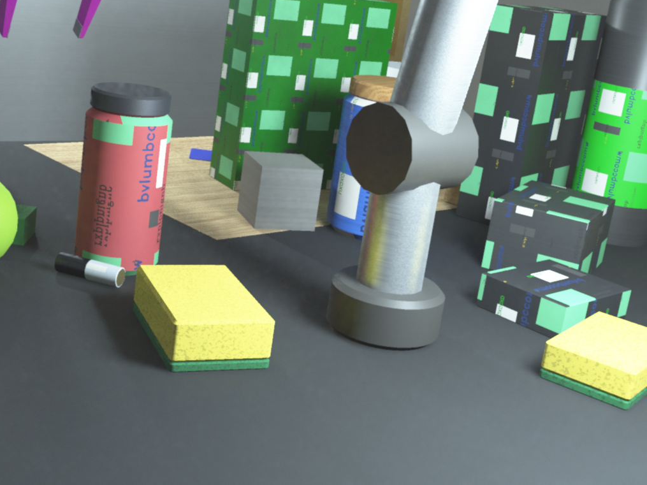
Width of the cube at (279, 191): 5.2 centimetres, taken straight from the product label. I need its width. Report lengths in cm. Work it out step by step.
Real span ≈ 5.2 cm (from the question)
So the width is 5.2 cm.
